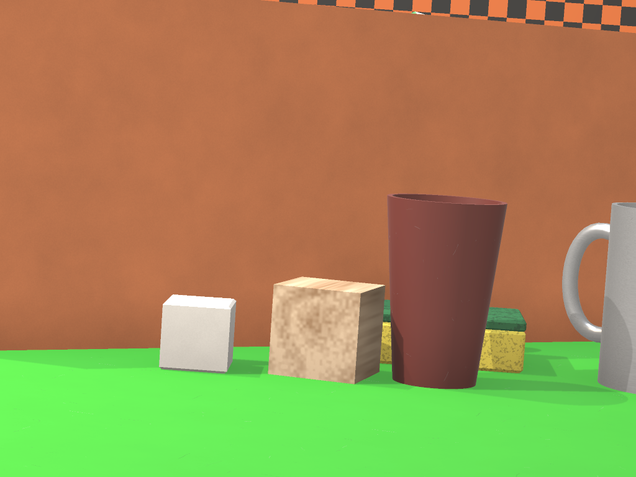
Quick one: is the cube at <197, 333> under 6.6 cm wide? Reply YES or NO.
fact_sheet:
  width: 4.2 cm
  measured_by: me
YES.
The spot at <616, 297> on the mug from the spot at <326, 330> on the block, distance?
I get 18 cm.
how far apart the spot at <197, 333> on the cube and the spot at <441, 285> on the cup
14.3 cm
